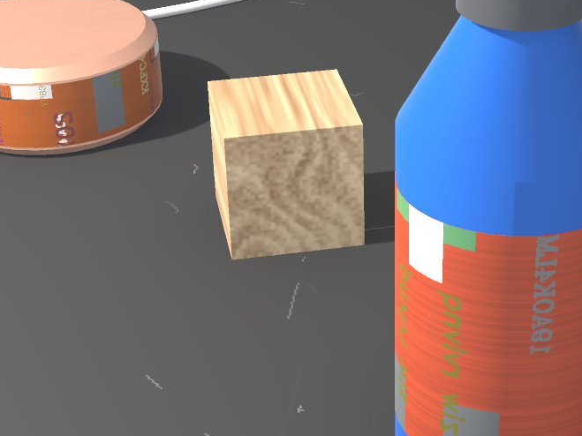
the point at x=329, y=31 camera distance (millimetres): 653
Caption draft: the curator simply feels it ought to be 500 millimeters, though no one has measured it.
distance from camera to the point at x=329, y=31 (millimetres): 653
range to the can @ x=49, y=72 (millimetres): 538
